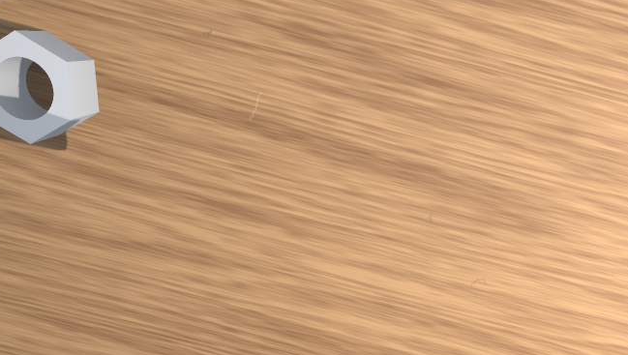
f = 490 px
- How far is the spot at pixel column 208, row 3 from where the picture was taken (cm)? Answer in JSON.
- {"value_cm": 20.3}
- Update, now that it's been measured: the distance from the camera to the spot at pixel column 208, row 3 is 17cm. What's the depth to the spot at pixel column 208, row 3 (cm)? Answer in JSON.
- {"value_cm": 17}
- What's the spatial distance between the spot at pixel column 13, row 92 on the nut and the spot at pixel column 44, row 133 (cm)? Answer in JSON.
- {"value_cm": 2.2}
